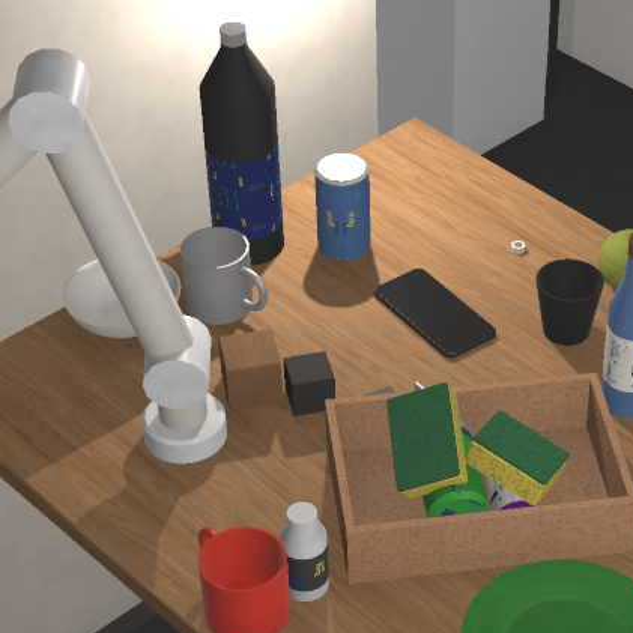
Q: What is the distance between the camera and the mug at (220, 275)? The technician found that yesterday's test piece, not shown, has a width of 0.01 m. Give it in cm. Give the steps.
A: Real size ≈ 8.1 cm
Edges: (185, 287), (248, 263)
Size in the image = √((248 − 185)² + (287 − 263)²) = 67 px
Focal length ≈ 1840 px
Depth = focal length × real size ÷ size in the image = 1840 × 8.1 ÷ 67 = 222.4 cm
